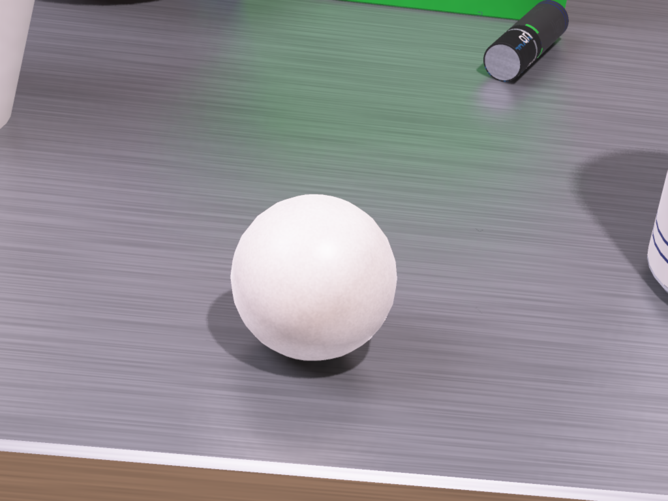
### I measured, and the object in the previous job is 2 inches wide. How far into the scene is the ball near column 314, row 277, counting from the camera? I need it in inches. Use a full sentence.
The ball near column 314, row 277 has a depth from the camera of 20 inches.

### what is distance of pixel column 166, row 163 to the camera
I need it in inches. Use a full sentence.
Pixel column 166, row 163 is at a depth of 24.3 inches.

